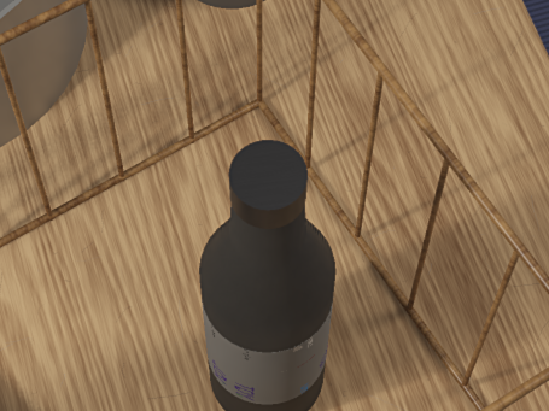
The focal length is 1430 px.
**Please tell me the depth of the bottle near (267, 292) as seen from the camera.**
0.593 meters.

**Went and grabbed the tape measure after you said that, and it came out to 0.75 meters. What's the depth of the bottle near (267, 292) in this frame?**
0.75 meters.

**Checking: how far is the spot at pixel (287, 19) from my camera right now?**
1.068 meters.

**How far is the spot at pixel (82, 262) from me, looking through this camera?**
0.982 meters.

